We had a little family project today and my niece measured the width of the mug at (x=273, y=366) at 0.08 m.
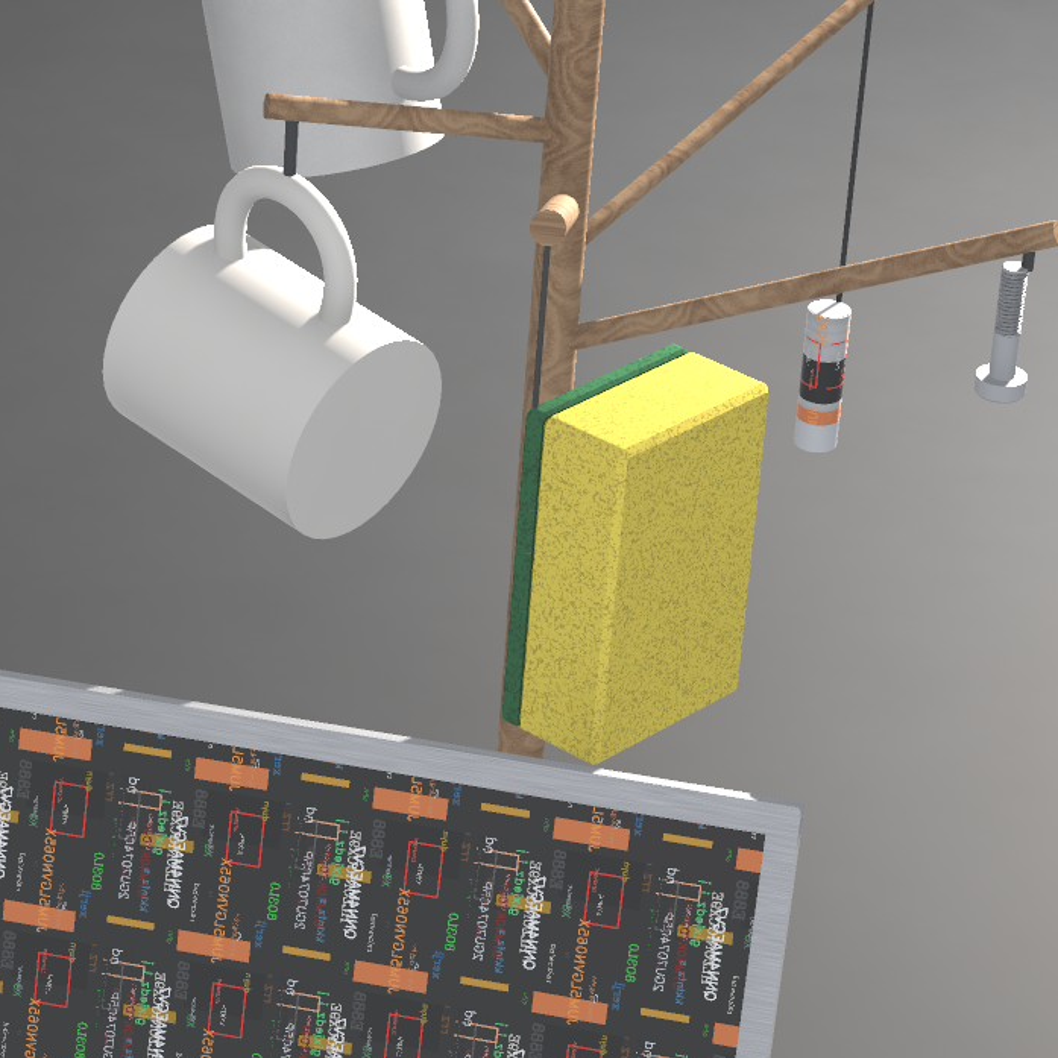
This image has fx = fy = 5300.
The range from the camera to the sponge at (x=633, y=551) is 1.2 m.
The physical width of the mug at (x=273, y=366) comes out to 0.08 m.
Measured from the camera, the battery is 1.4 m away.
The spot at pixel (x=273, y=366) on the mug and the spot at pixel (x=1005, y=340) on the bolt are 0.17 m apart.
